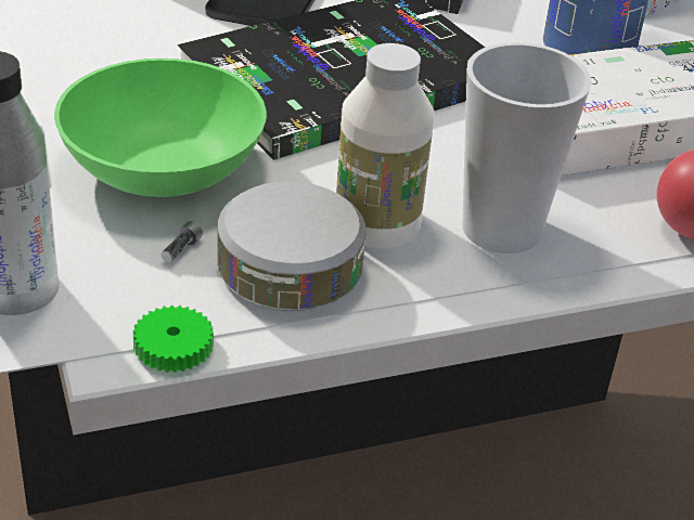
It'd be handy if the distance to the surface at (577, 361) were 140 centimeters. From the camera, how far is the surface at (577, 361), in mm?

1890 millimetres

